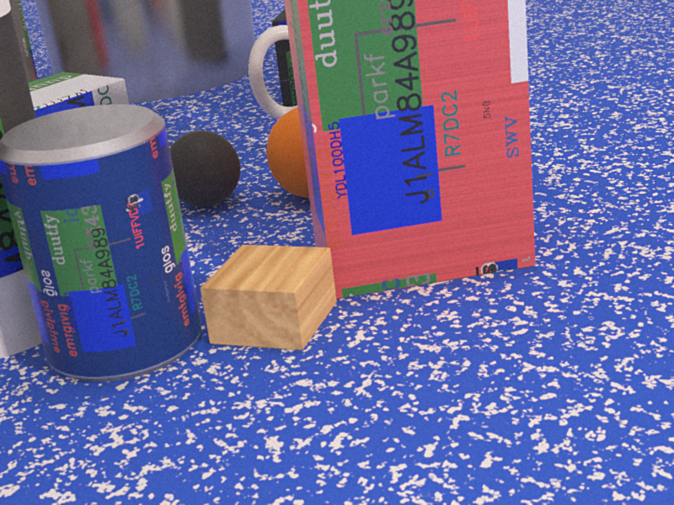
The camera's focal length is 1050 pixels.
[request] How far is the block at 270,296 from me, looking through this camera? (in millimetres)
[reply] 474
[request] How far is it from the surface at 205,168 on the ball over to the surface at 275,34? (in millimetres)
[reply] 141
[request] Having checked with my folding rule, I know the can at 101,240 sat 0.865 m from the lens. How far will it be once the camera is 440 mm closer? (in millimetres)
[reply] 425
